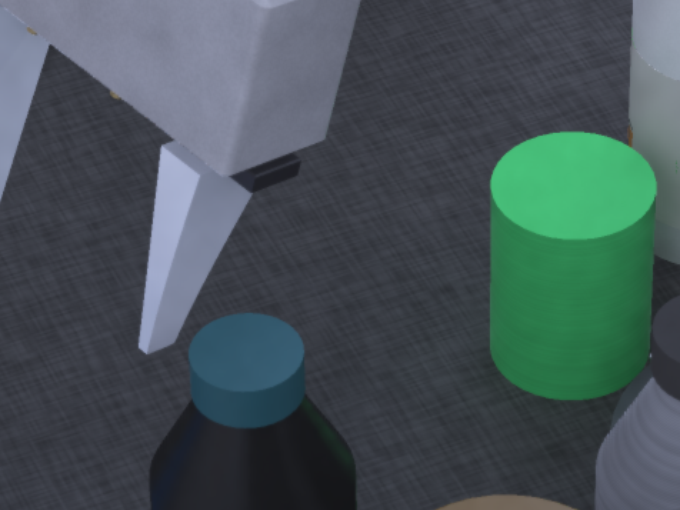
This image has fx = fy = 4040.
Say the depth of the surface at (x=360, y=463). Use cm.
That's 122.6 cm.
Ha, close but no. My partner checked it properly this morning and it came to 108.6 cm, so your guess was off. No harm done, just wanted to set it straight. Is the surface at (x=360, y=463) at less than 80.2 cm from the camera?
No.
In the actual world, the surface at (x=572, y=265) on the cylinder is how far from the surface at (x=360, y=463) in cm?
I get 7.9 cm.
